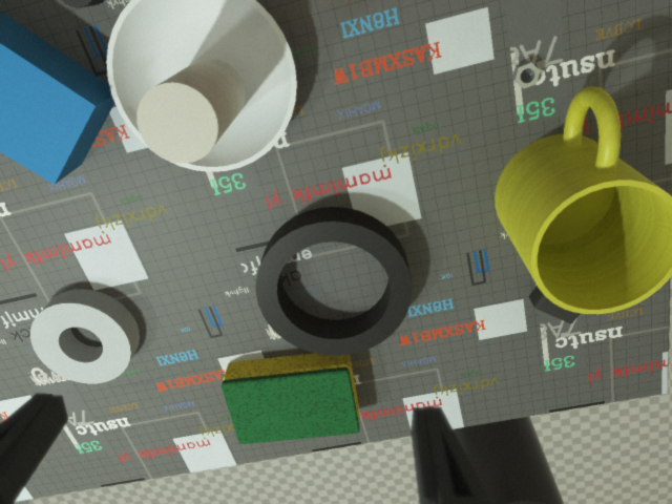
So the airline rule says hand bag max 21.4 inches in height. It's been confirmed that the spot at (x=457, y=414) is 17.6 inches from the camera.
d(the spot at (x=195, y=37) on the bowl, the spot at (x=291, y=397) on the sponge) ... 9.9 inches
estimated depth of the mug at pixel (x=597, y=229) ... 14.1 inches
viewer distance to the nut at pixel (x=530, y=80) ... 12.7 inches
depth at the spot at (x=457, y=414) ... 17.6 inches
